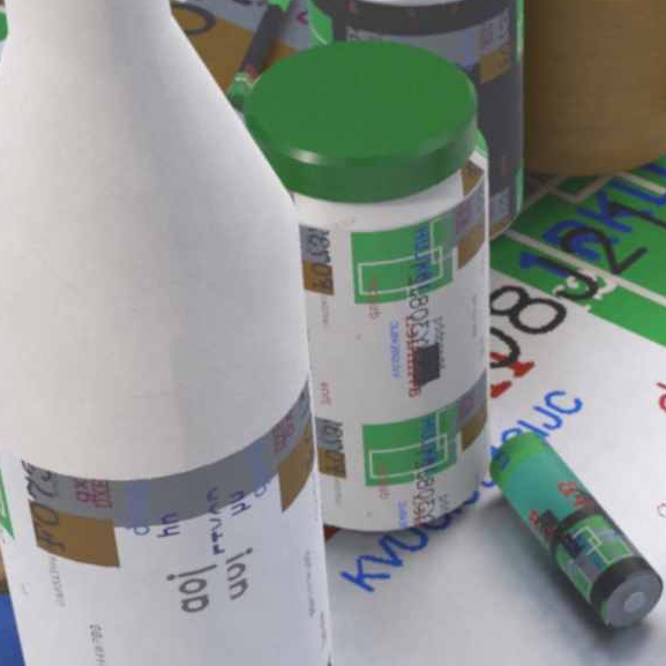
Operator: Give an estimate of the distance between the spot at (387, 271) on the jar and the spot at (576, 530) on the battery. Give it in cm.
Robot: Close to 10 centimetres.
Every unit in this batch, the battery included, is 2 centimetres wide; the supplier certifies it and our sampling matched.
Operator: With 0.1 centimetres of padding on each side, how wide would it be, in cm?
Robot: It works out to 2.2 centimetres.
